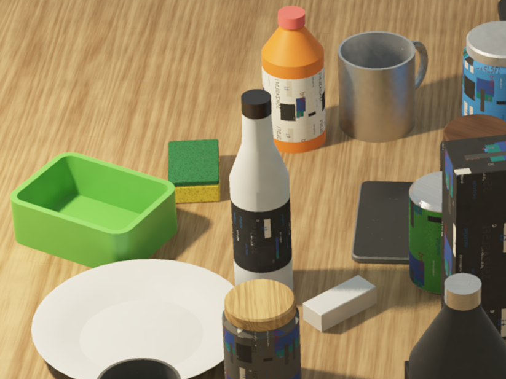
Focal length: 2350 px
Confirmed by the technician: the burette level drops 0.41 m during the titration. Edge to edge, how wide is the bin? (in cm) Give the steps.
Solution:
Depth: about 249.9 cm
Edge pixels: (15, 189), (171, 237)
Size in pixels = sqrt((171 - 15)^2 + (237 - 189)^2) = 163 px
True size = depth * size in pixels / focal length = 249.9 * 163 / 2350 = 17.3 cm
